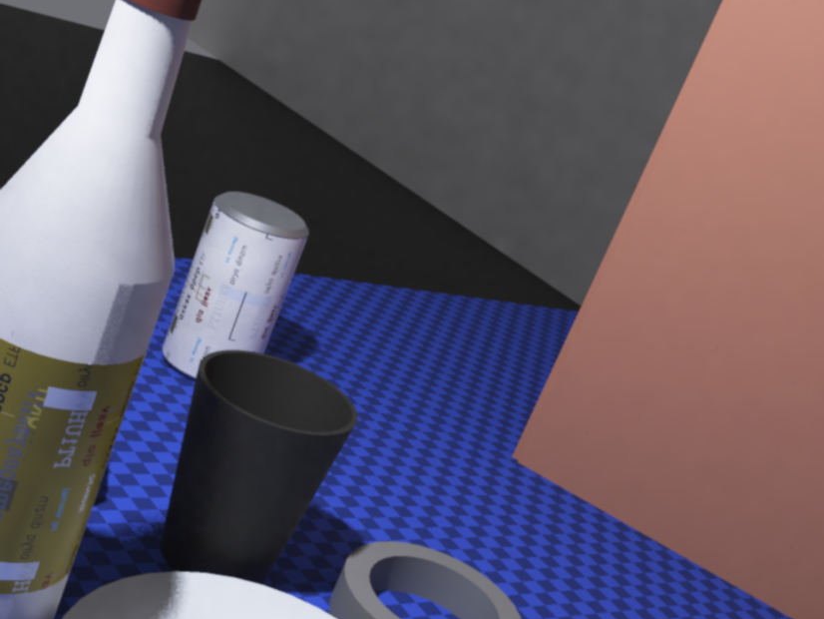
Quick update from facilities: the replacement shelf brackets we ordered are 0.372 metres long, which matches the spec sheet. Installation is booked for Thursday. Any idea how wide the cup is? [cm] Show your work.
Distance ≈ 66.9 cm
Edge pixels: (179, 453), (320, 484)
Apparent size = √((320 - 179)² + (484 - 453)²) = 144 px
Focal length ≈ 1320 px
Physical size = distance × apparent size / focal length = 66.9 × 144 / 1320 = 7.3 cm
